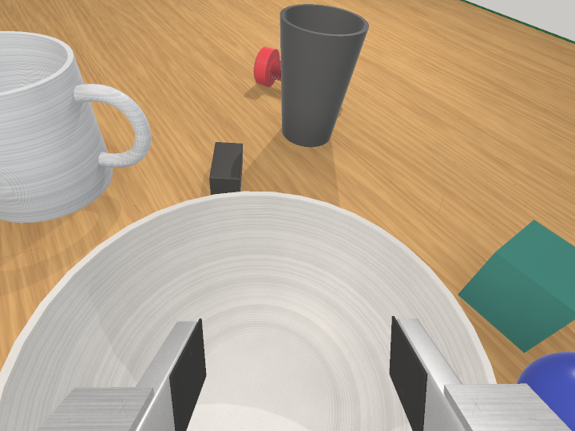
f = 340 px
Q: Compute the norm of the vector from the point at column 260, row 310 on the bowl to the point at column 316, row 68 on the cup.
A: roughly 0.172 meters
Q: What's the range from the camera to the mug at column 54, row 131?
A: It's about 0.193 meters away.
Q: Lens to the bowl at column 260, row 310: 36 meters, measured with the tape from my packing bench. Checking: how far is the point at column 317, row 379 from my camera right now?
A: That's 0.168 meters.
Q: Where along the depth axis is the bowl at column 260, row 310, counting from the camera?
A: That 36 meters doesn't fit this picture. I'd estimate 0.187 meters.
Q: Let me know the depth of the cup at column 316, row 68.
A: I'd say 0.247 meters.
